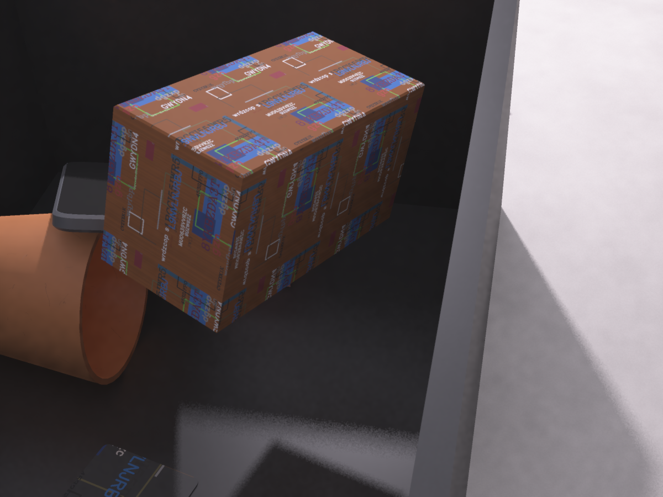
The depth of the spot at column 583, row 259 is 0.6 metres.
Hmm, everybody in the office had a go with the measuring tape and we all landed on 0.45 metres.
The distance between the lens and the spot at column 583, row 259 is 0.45 metres.
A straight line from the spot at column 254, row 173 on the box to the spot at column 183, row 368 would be 0.15 metres long.
